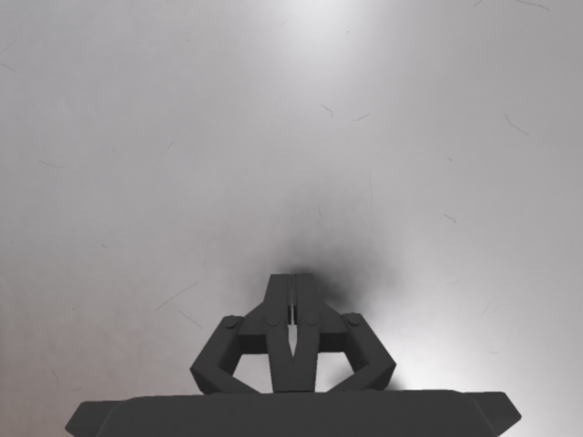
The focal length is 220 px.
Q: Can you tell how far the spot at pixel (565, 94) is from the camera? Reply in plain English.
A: Seen from the camera, the spot at pixel (565, 94) lies at a depth of 9.6cm.
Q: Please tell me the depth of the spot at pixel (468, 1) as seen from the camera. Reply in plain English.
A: Relative to the camera, the spot at pixel (468, 1) sits at a depth of 10.5cm.
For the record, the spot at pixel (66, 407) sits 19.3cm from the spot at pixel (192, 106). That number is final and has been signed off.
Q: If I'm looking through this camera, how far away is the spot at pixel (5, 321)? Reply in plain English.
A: The range from the camera to the spot at pixel (5, 321) is 14.1cm.
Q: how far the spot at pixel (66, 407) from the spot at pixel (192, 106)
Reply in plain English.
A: As the crow flies, the spot at pixel (66, 407) to the spot at pixel (192, 106) is 19.3cm.
